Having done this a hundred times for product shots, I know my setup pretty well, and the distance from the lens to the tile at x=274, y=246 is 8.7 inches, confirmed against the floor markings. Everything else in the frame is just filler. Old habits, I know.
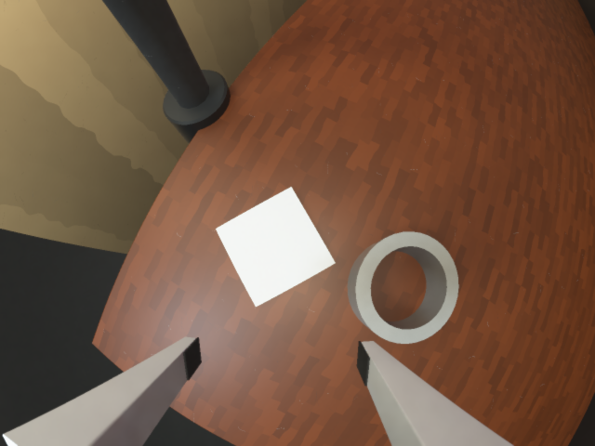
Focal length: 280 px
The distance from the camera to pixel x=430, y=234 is 8.7 inches.
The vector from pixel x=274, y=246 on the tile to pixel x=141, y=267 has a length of 5 inches.
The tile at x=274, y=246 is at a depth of 8.7 inches.
